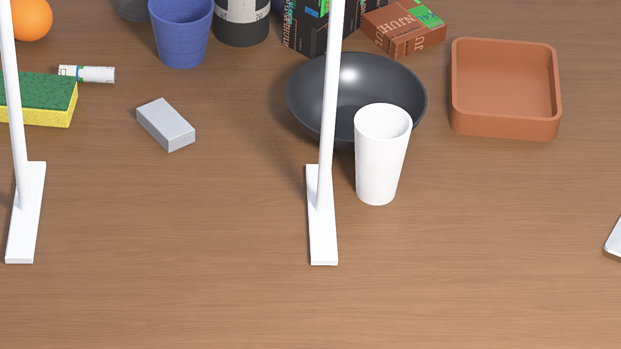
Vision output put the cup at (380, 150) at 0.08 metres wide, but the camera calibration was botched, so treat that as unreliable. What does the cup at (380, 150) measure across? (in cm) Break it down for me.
Depth ≈ 166.6 cm
Endpoints: (355, 154), (404, 154)
Size in pixels = 404 - 355 = 49 px
Focal length ≈ 1450 px
Physical size = depth × size in pixels / focal length = 166.6 × 49 / 1450 = 5.6 cm
